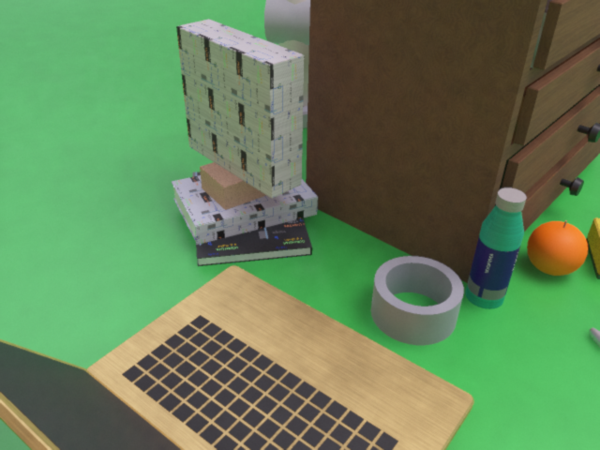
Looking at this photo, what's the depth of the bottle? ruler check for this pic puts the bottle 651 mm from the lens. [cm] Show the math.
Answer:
Depth ≈ 65.1 cm (given)
Answer: 65.1 cm
